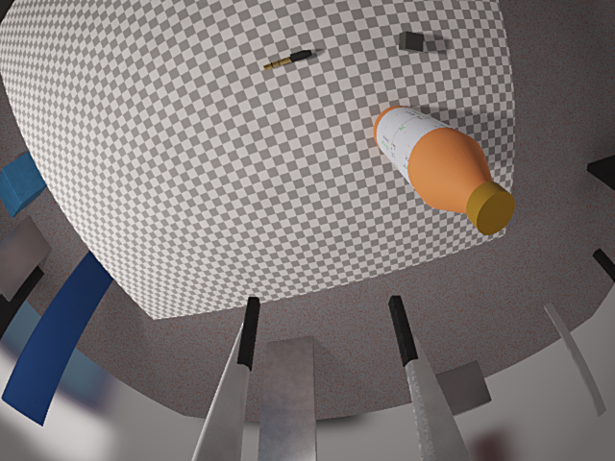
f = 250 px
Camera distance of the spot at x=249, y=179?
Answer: about 0.306 m
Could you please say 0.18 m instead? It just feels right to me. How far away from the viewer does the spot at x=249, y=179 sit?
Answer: about 0.306 m
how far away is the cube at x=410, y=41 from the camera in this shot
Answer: about 0.193 m
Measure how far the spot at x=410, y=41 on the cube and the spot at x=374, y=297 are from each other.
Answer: about 1.54 m
